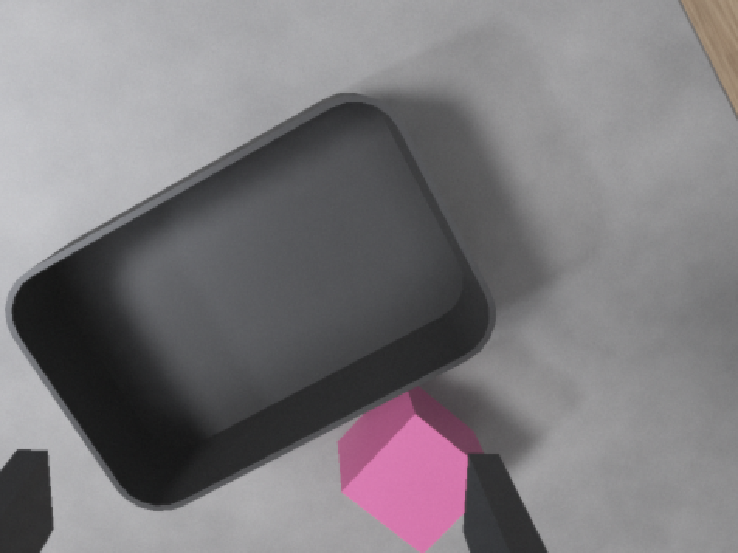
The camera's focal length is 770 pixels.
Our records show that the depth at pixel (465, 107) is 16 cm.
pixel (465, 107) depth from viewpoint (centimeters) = 16
